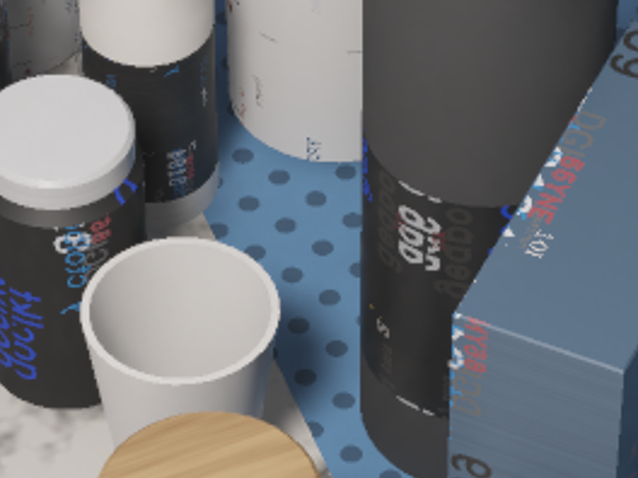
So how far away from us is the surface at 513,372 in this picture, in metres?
1.37 m
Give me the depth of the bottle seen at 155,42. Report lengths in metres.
1.59 m
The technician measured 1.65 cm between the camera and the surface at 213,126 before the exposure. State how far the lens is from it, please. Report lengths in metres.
About 1.65 m, going by the photo. Is 1.65 cm a typo?
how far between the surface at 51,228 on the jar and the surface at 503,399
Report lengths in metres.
0.22 m
